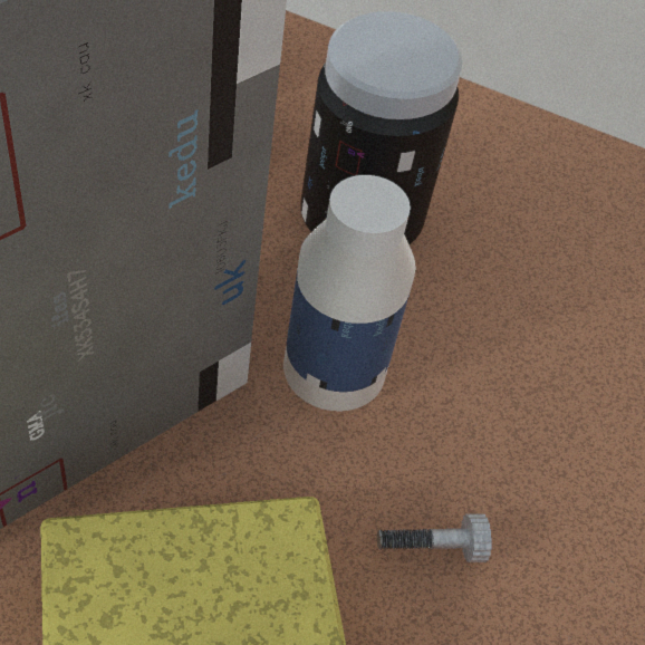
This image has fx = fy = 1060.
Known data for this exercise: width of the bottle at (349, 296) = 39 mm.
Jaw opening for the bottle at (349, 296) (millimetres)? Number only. 39
